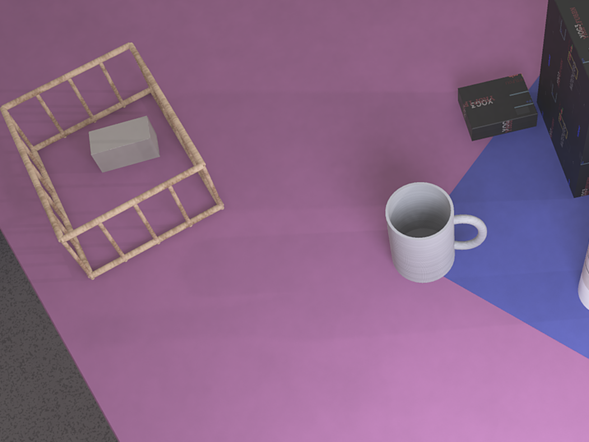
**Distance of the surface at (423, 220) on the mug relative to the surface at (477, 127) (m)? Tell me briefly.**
roughly 0.15 metres

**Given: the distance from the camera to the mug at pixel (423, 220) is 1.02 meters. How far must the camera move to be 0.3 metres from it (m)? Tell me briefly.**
It works out to 0.72 metres.

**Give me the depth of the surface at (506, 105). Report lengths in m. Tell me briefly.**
That's 1.08 metres.

